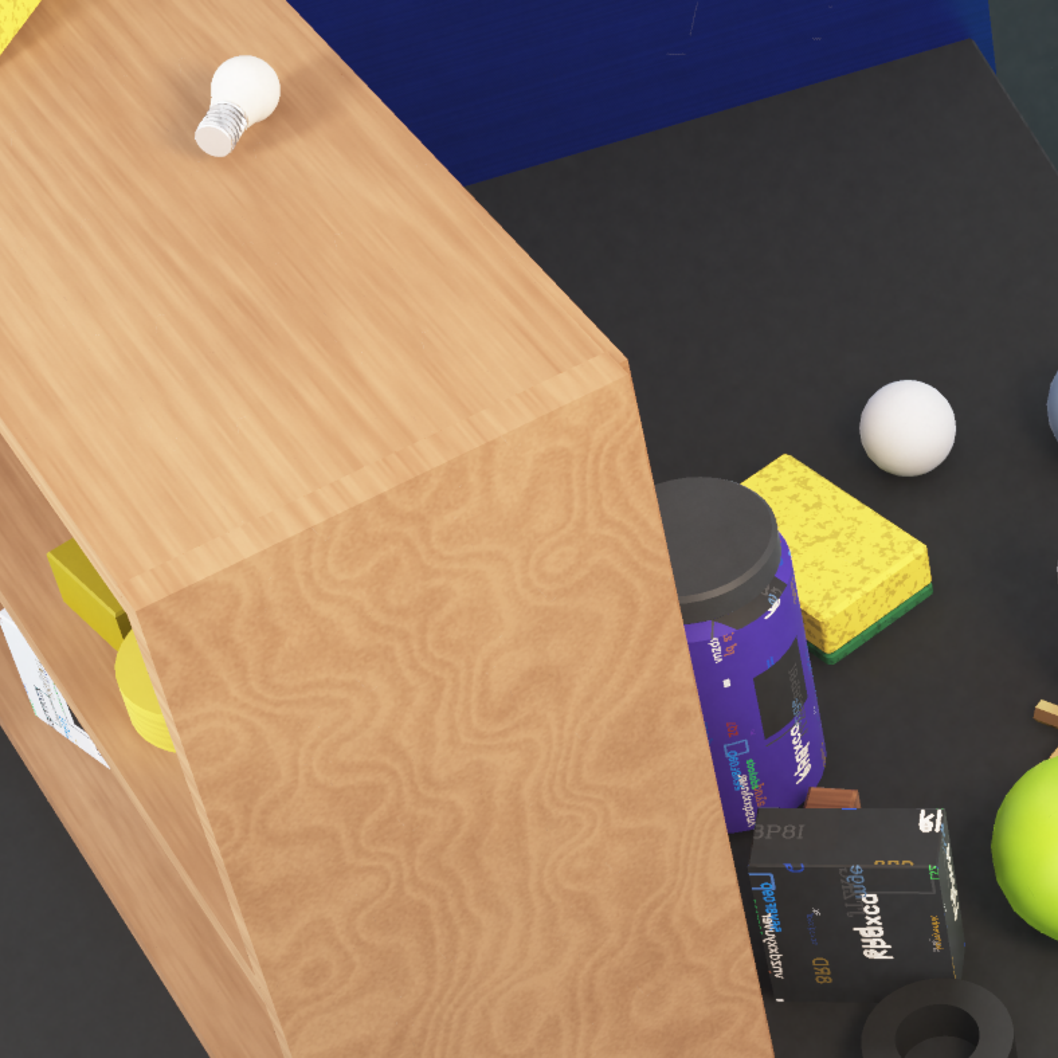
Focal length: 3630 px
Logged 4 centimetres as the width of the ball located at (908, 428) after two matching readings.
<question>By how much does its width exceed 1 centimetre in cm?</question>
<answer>3 centimetres</answer>
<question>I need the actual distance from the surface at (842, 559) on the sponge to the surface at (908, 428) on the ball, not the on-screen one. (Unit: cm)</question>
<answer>8 centimetres</answer>
